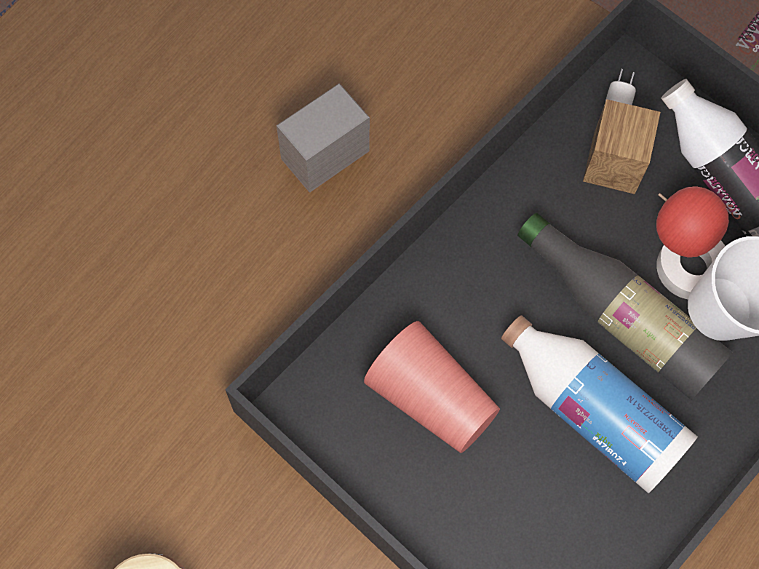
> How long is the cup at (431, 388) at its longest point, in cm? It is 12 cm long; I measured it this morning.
Along its longest axis, the cup at (431, 388) measures 12 cm.
